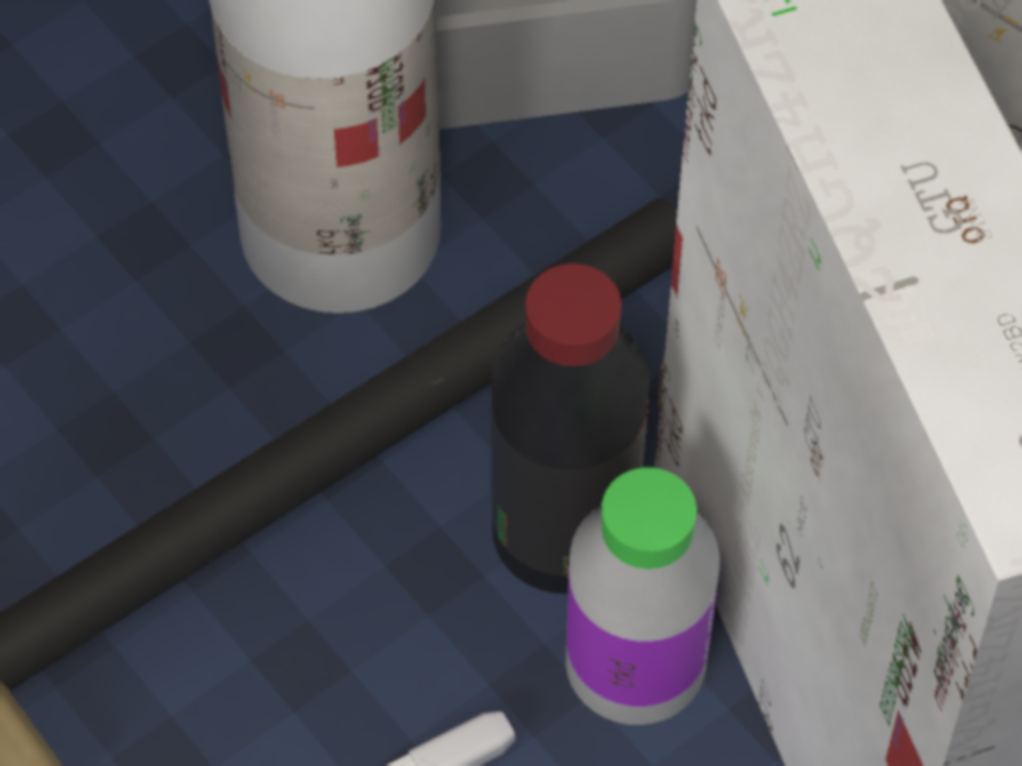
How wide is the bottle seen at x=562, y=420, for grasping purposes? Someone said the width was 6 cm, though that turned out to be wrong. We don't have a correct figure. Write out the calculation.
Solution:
Distance ≈ 107.2 cm
Edge pixels: (492, 429), (644, 429)
Size in the image = 644 − 492 = 152 px
Focal length ≈ 3250 px
Actual size = distance × size in the image ÷ focal length = 107.2 × 152 ÷ 3250 = 5.0 cm
